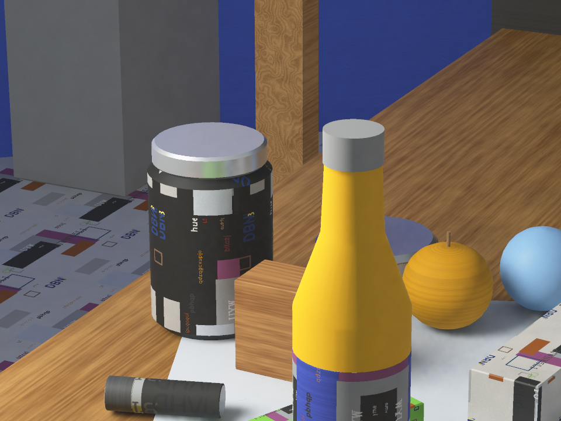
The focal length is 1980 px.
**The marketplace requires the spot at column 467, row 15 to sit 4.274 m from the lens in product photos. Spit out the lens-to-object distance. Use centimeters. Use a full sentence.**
The depth of the spot at column 467, row 15 is 429 centimeters.

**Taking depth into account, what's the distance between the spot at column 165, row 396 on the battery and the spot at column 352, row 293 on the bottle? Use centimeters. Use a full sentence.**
The 3D distance between the spot at column 165, row 396 on the battery and the spot at column 352, row 293 on the bottle comes to 24.4 centimeters.

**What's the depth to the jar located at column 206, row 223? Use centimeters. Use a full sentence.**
In camera coordinates, the jar located at column 206, row 223 has a depth of 124.9 centimeters.

